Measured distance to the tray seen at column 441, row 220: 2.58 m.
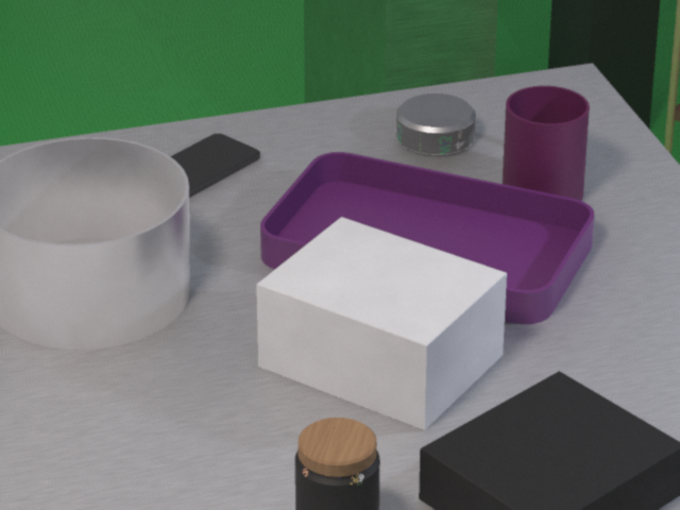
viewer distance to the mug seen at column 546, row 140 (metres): 2.55
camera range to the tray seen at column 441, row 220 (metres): 2.58
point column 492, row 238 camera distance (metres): 2.55
